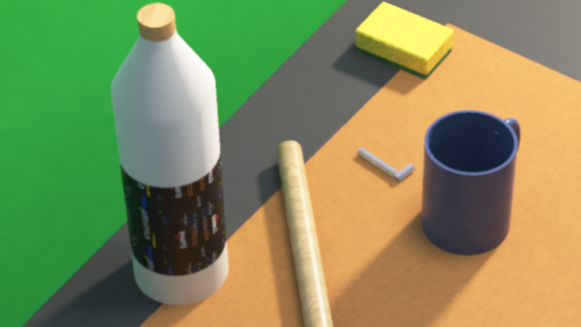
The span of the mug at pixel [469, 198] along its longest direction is 14cm.
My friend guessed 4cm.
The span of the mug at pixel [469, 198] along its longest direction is 14cm.
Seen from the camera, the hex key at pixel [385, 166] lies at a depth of 177cm.
